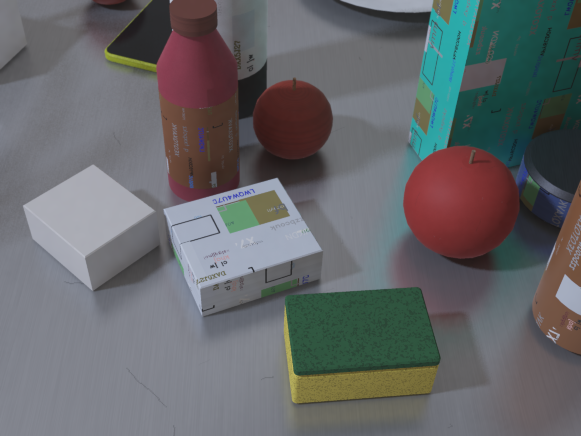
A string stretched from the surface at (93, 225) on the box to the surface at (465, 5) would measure 28.3 cm.
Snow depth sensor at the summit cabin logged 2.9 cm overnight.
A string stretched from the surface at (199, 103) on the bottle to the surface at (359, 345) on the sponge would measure 19 cm.
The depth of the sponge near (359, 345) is 45.6 cm.
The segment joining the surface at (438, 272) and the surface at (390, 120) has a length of 16.8 cm.
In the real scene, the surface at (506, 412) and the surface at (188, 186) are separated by 26.8 cm, point to point.
